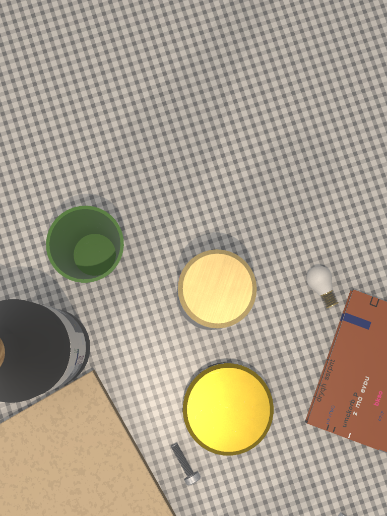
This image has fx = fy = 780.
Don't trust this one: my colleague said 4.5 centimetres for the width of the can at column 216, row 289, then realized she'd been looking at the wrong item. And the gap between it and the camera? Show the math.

Real size ≈ 6.5 cm
Opposite edges: (177, 289), (256, 289)
Apparent size = 256 - 177 = 79 px
Distance from the camera = focal length × real size / apparent size = 780 × 6.5 / 79 = 64.2 cm
